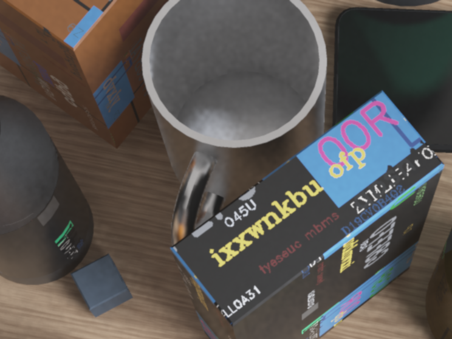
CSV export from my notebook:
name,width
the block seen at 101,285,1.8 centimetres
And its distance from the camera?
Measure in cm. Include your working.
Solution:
Real size = 1.8 cm (from the question)
Edges: (82, 296), (120, 275)
Size in the image = √((120 - 82)² + (296 - 275)²) = 43 px
Focal length ≈ 1360 px
Distance = focal length · real size / size in the image = 1360 · 1.8 / 43 = 56.9 cm
